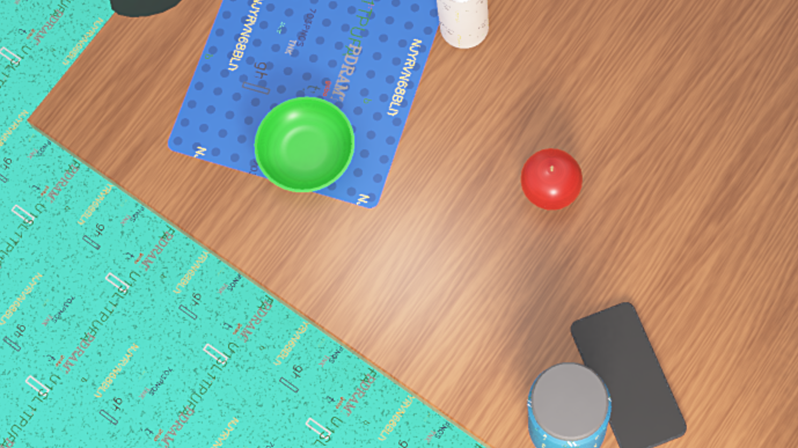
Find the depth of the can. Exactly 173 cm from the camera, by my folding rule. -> It's 173 cm.
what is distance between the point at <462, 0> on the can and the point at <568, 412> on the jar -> I get 43 cm.
